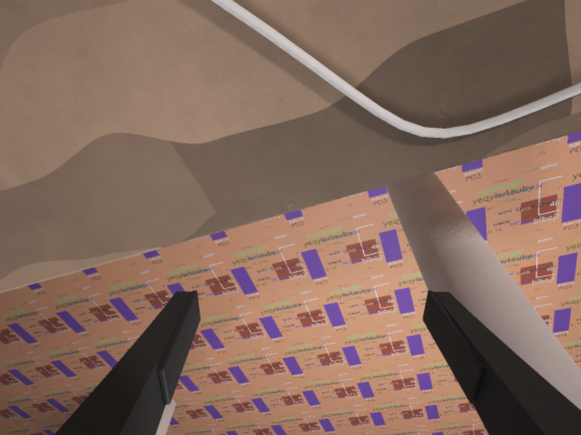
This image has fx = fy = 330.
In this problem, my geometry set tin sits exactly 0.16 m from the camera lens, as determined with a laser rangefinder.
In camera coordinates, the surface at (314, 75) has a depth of 0.12 m.
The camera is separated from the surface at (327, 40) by 0.12 m.
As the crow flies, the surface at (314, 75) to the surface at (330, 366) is 1.82 m.
